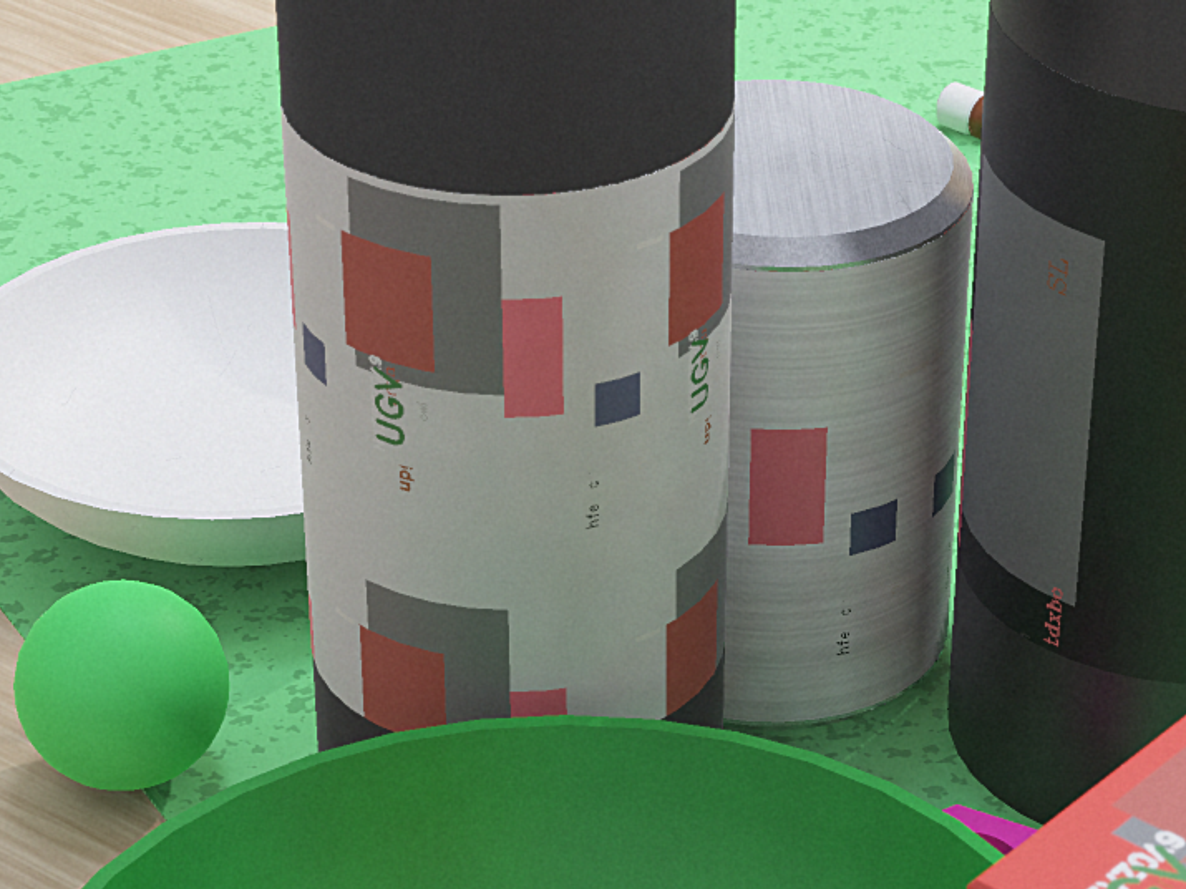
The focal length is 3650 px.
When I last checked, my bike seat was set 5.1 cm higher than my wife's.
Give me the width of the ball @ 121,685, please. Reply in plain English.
Around 3.9 cm, I'd say.

